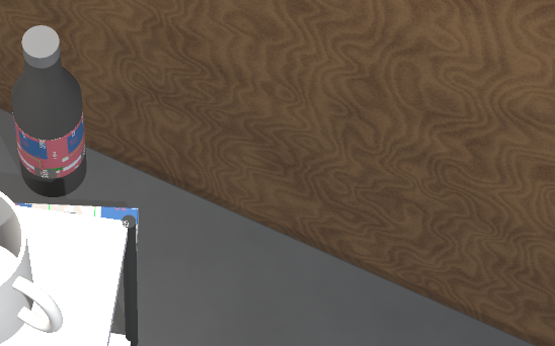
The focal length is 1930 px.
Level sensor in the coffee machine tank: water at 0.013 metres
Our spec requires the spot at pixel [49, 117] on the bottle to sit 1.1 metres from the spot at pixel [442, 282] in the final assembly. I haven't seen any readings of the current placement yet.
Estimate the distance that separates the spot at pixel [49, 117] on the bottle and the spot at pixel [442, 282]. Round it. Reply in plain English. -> I'd say 0.8 metres.
